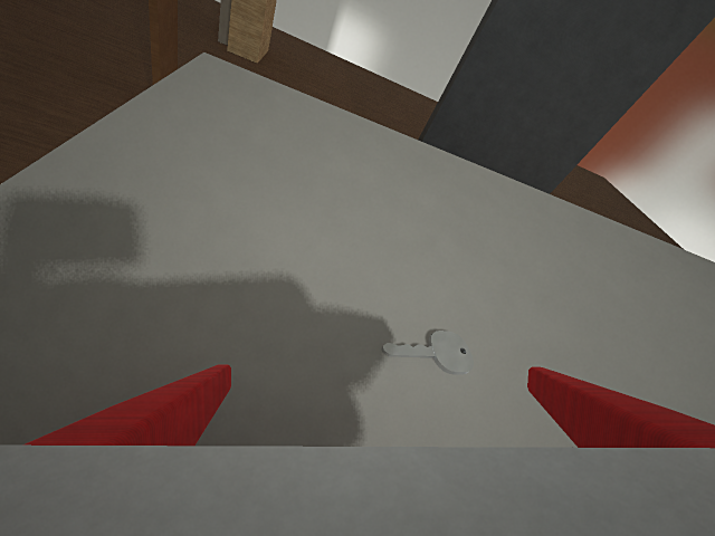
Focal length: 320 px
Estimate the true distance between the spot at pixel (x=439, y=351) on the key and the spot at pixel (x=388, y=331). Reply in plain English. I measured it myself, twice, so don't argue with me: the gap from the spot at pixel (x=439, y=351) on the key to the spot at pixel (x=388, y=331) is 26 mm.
I get 26 mm.
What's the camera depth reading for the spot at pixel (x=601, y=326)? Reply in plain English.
The depth is 228 mm.
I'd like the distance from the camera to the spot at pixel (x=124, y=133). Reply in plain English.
That's 176 mm.
